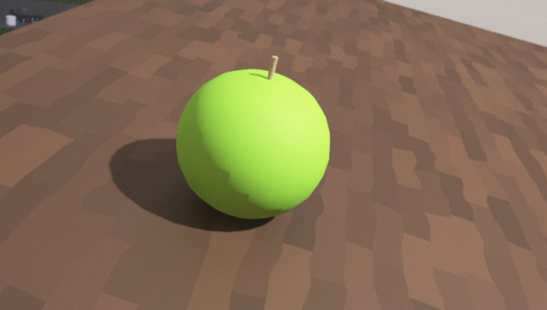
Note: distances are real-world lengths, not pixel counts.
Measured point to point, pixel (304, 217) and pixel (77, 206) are 10.5 cm apart.
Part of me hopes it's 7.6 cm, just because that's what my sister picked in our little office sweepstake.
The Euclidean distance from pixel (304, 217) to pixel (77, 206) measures 10.5 cm.
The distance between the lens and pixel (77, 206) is 20.8 cm.
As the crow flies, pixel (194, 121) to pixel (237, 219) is 5.4 cm.
